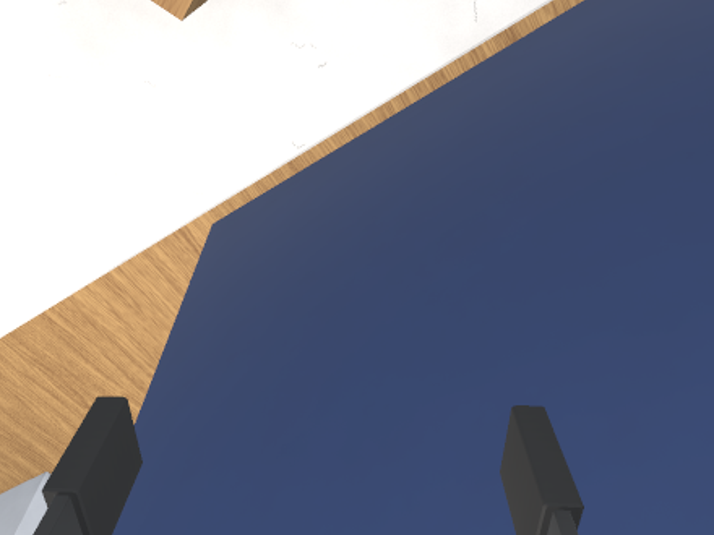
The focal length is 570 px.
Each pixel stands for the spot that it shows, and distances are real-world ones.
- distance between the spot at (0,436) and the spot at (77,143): 152.6 centimetres
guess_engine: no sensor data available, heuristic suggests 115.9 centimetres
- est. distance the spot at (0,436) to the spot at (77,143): 152.6 centimetres
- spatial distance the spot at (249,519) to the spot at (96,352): 101 centimetres
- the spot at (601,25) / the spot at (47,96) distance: 80.4 centimetres
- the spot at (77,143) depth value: 31.5 centimetres
